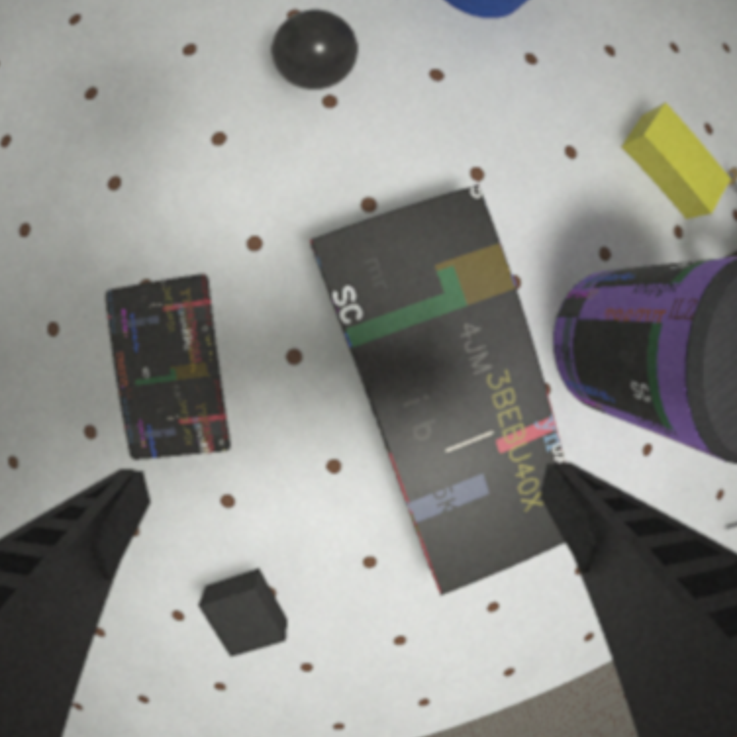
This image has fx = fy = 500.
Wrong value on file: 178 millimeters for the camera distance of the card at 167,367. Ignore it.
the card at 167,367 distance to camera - 225 millimeters.
